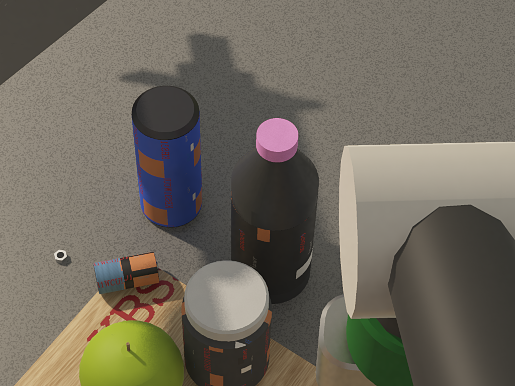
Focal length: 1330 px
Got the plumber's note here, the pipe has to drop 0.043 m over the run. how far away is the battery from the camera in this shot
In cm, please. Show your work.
True span: about 5.1 cm
Edge pixels: (96, 278), (158, 266)
Apparent span = sqrt((158 - 96)^2 + (278 - 266)^2) = 63 px
Depth = focal length * true span / apparent span = 1330 * 5.1 / 63 = 107.7 cm
